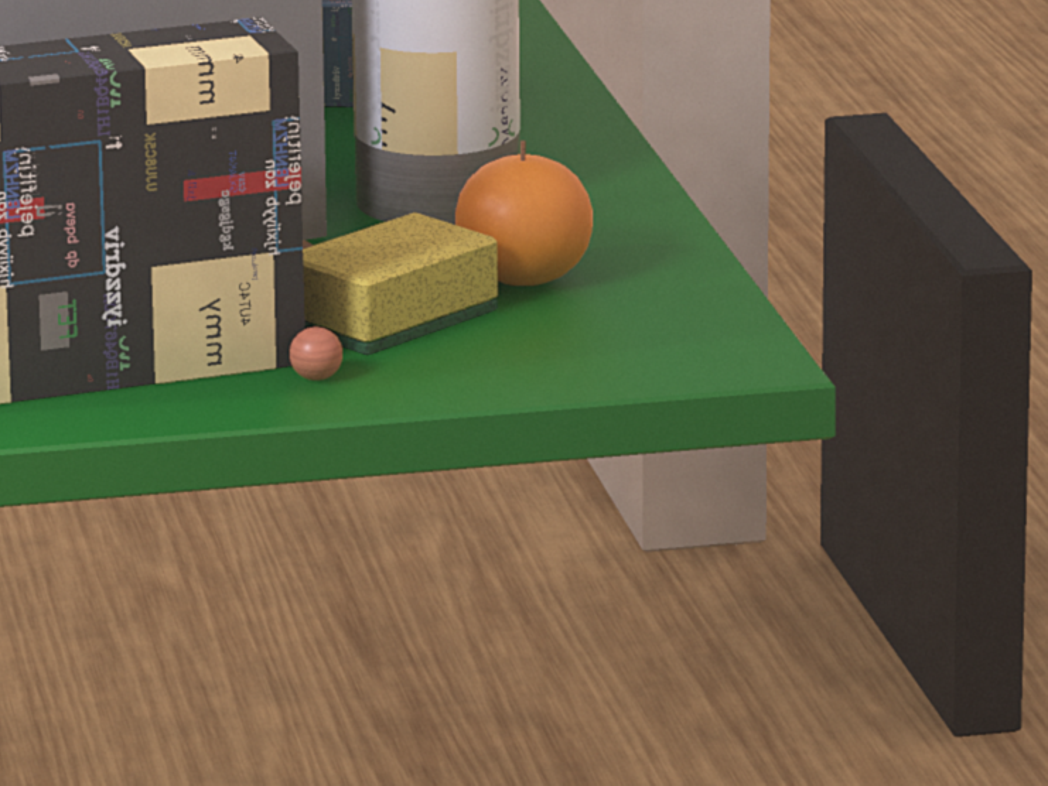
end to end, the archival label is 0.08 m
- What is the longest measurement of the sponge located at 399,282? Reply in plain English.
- The overall length of the sponge located at 399,282 works out to 0.1 m.
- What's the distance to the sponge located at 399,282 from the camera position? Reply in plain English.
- The range from the camera to the sponge located at 399,282 is 2.54 m.
